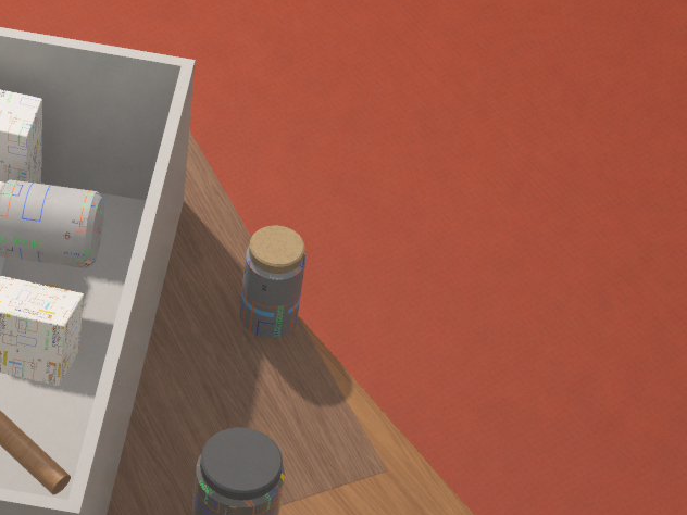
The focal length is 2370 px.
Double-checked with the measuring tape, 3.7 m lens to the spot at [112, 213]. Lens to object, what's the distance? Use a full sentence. The distance from the camera to the spot at [112, 213] is 3.7 m.
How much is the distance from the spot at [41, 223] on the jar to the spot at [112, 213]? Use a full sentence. The straight-line distance between the spot at [41, 223] on the jar and the spot at [112, 213] is 0.31 m.
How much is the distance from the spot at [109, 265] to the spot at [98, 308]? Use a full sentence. The 3D distance between the spot at [109, 265] and the spot at [98, 308] comes to 0.09 m.
